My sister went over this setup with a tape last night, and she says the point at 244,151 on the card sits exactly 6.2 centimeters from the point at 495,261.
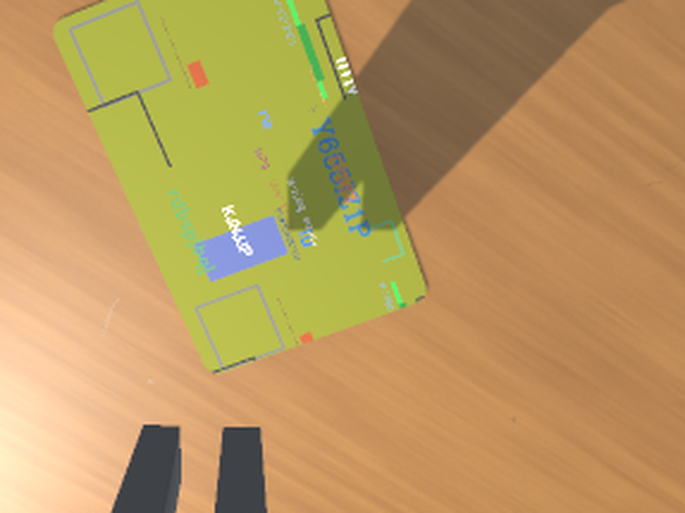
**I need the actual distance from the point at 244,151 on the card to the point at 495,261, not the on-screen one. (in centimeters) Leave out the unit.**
6.2

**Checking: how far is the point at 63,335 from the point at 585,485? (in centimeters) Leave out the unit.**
13.3

